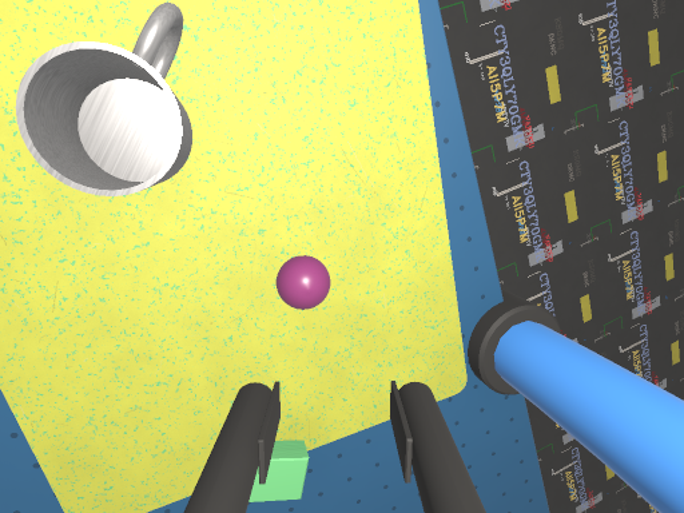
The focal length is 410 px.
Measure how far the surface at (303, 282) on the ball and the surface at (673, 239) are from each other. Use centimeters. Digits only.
156.4
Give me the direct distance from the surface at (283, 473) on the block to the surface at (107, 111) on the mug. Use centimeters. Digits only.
29.2
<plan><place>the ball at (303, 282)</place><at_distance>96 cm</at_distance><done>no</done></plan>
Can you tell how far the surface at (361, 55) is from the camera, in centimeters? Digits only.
29.4
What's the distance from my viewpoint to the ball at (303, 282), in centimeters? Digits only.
28
